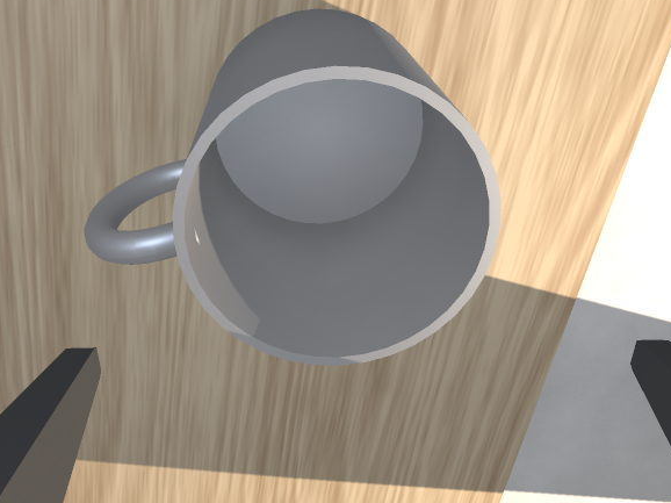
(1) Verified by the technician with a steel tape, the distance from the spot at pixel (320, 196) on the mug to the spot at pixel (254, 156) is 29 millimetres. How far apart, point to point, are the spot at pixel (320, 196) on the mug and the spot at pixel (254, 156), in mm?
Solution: 29 millimetres
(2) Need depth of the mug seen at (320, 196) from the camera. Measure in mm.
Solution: 253 millimetres
